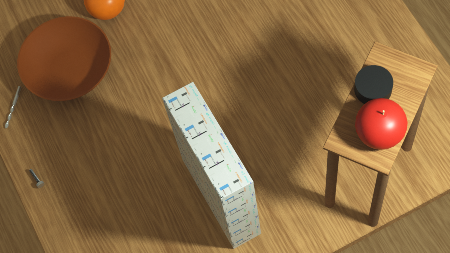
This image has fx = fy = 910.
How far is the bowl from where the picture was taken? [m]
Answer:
Approximately 1.76 m.
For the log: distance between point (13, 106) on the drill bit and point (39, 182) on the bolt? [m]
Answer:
Approximately 0.17 m.
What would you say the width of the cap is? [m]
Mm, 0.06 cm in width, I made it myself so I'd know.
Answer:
0.06 cm can't be right. It looks like about 0.06 m.
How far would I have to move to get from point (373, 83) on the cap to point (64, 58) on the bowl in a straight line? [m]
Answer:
Approximately 0.68 m.
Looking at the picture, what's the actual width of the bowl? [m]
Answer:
Approximately 0.18 m.
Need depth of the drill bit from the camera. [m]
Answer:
Approximately 1.72 m.
